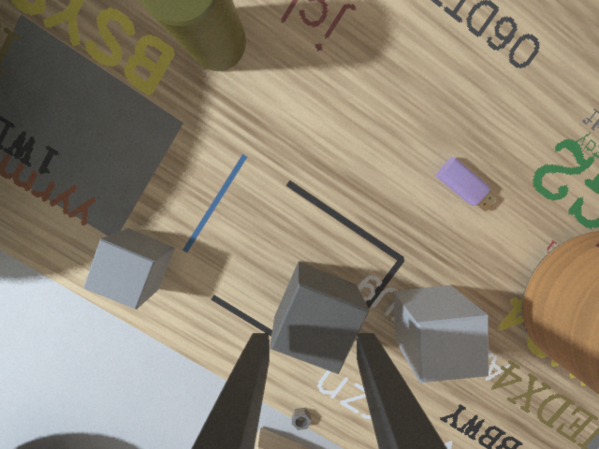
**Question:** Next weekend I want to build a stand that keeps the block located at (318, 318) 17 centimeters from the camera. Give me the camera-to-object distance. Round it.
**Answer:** 14 centimeters

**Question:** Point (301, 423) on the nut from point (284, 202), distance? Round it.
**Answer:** 13 centimeters

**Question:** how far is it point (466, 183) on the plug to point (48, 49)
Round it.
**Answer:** 20 centimeters

